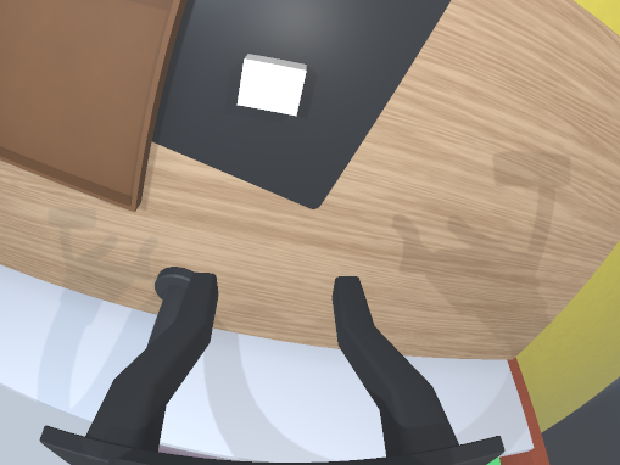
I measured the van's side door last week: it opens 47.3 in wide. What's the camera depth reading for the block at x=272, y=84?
13.5 in
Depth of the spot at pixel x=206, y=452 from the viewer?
19.6 in
